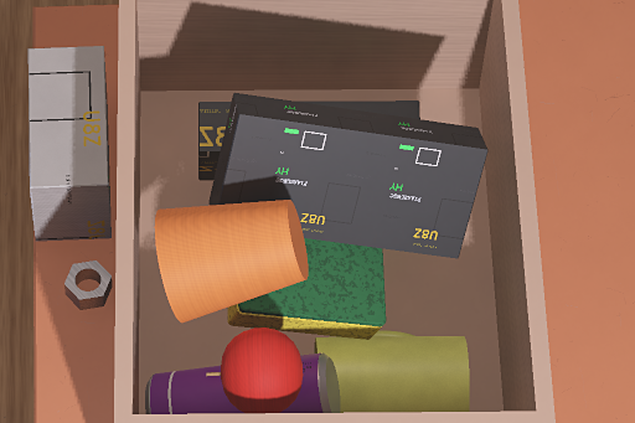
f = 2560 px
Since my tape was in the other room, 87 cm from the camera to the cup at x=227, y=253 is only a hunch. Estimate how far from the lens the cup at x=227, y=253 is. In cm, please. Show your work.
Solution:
Real size ≈ 6.9 cm
Edge pixels: (222, 204), (241, 302)
Apparent size = √((241 - 222)² + (302 - 204)²) = 100 px
Depth = focal length × real size / apparent size = 2560 × 6.9 / 100 = 176.6 cm
